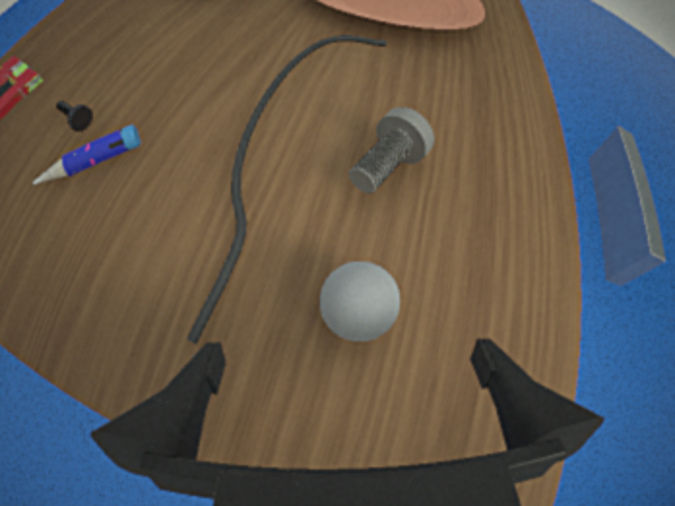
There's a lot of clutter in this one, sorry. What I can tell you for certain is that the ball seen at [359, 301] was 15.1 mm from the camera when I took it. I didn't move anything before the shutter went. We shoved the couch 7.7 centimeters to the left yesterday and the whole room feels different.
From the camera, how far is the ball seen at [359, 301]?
About 15.1 centimeters, going by the photo. Is 15.1 mm a typo?
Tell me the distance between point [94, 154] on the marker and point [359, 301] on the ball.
21.9 centimeters
